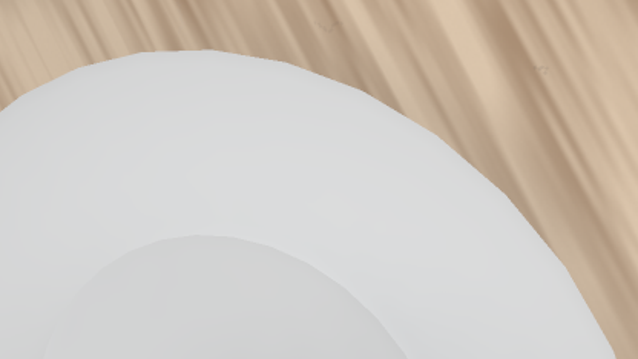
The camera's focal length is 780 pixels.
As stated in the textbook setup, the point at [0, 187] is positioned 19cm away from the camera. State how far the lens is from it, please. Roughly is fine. 19cm
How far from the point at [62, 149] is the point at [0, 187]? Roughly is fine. Approx. 2cm
